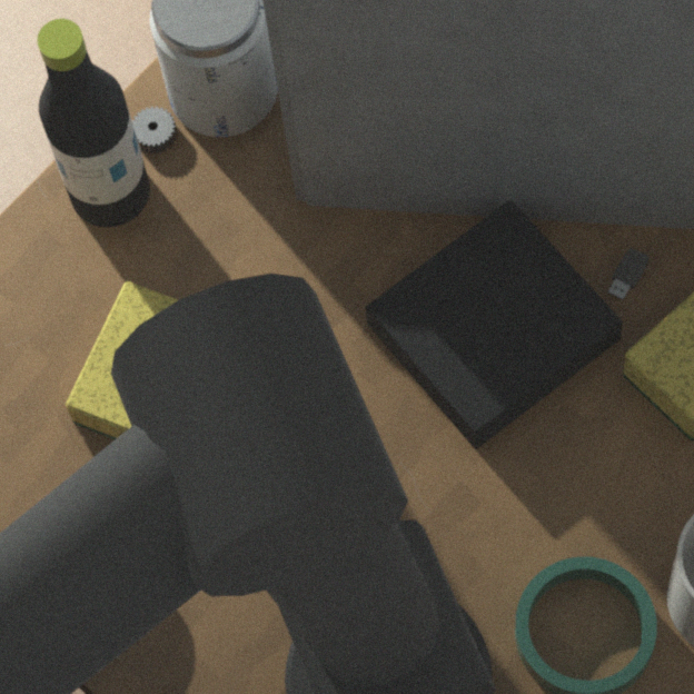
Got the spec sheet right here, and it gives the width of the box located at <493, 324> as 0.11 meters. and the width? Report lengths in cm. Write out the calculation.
Physical size ≈ 11.0 cm (given)
No estimate is needed, so the answer is 11.0 cm.
